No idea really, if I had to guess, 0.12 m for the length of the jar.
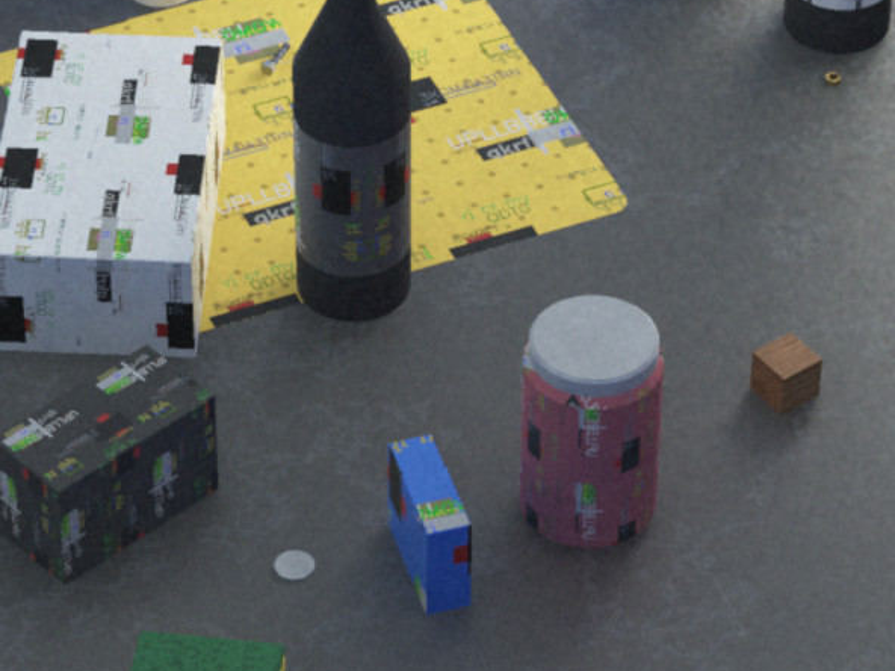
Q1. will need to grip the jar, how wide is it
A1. 0.08 m

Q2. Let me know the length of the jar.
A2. 0.16 m

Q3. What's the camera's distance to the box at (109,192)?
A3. 2.91 m

